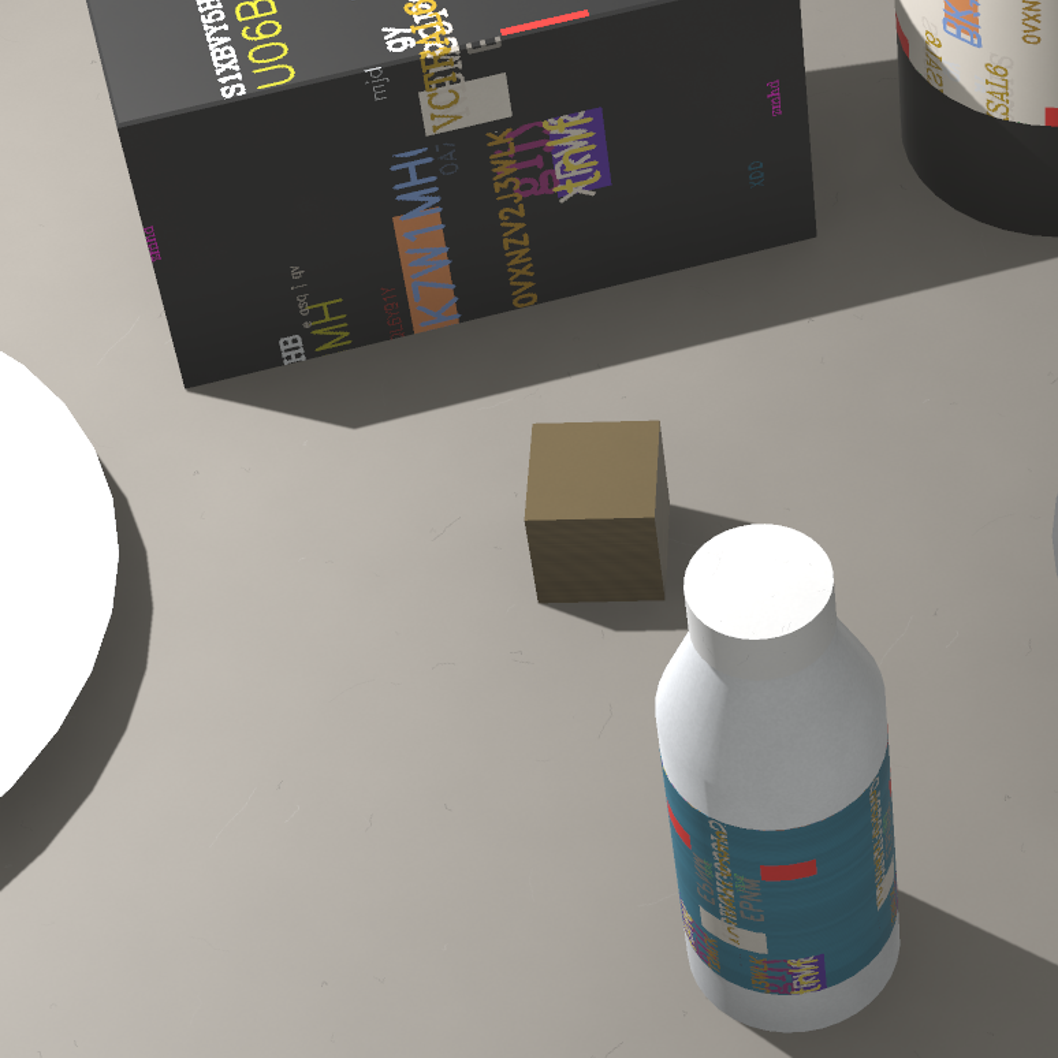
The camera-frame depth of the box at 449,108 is 36 inches.
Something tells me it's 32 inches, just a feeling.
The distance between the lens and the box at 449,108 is 36 inches.
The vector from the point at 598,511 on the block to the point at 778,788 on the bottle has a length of 6 inches.
